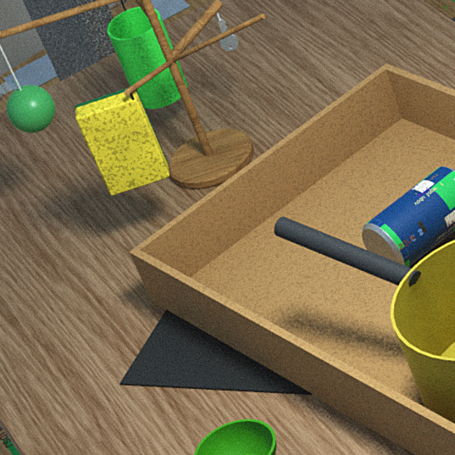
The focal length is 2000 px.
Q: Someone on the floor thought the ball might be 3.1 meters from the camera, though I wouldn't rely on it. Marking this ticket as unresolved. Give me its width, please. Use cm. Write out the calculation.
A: Depth ≈ 236.4 cm
Edge pixels: (6, 108), (54, 108)
Apparent size = 54 - 6 = 48 px
Actual size = depth × apparent size / focal length = 236.4 × 48 / 2000 = 5.7 cm
